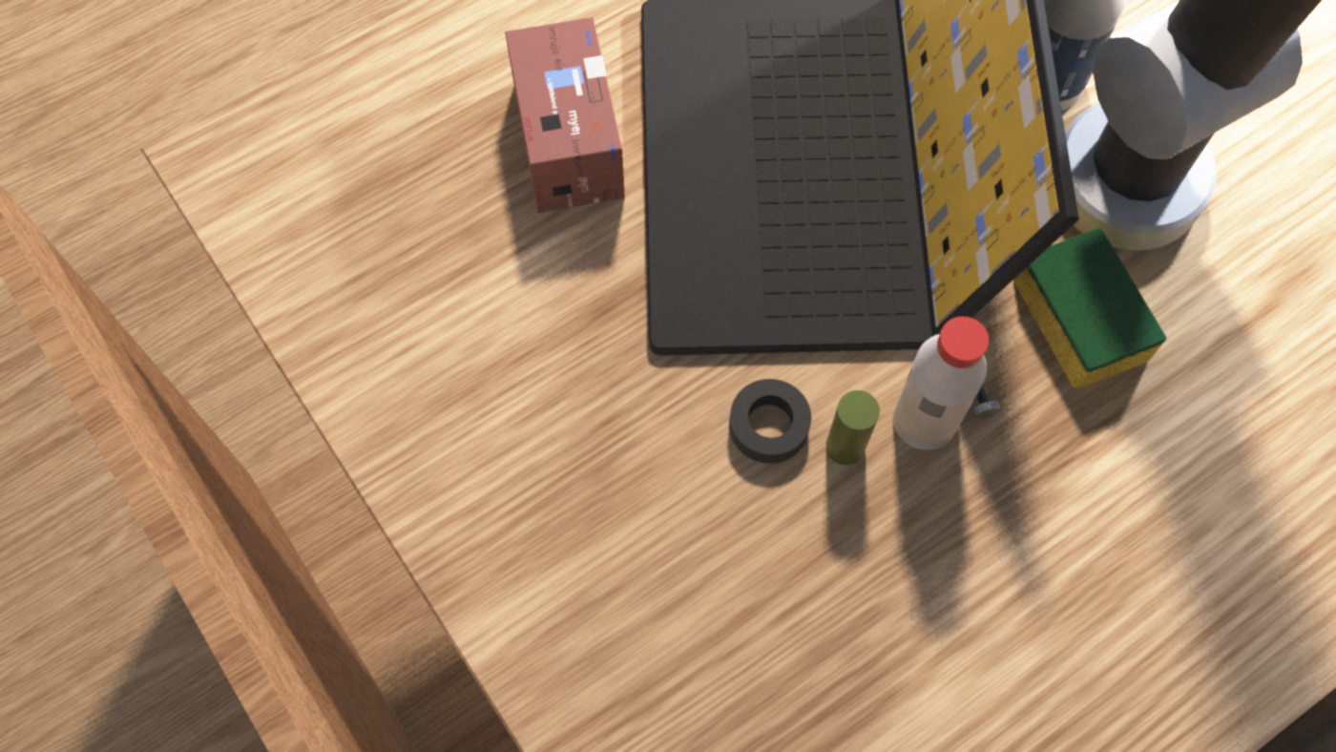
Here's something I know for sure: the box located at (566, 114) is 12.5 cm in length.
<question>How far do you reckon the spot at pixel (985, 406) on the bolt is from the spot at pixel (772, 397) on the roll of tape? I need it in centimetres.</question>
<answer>13.8</answer>
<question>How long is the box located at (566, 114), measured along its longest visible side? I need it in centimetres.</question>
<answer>12.5</answer>
